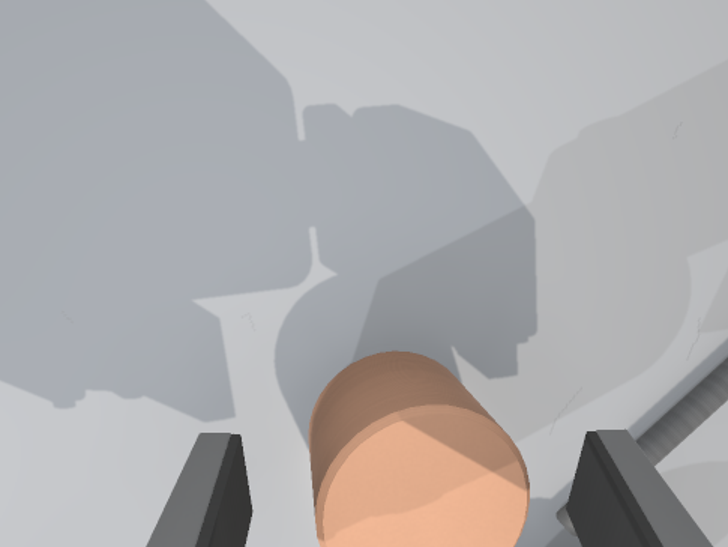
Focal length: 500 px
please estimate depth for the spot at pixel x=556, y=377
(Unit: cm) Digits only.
13.5
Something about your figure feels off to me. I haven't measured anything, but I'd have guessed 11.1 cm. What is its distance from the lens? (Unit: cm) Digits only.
13.5
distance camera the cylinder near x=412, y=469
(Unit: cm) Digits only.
9.4
